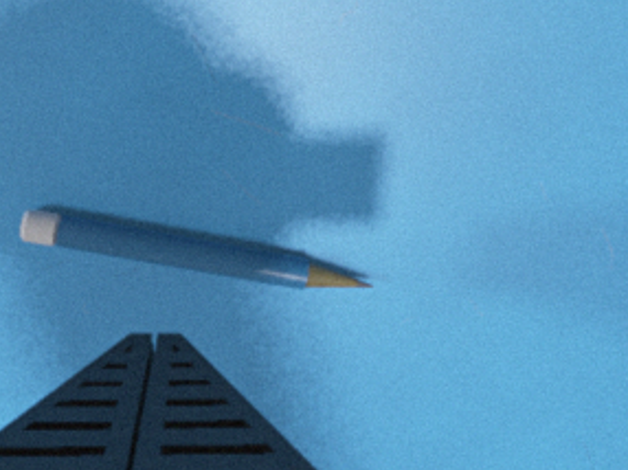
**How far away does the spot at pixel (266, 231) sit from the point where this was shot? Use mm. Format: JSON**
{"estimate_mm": 189}

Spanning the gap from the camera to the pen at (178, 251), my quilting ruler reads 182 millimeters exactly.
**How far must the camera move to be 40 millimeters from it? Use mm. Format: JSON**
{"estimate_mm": 142}

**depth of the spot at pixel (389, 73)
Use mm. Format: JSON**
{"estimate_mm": 178}

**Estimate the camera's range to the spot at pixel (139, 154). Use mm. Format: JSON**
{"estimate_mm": 178}

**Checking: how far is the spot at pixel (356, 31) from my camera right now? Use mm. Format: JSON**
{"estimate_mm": 173}

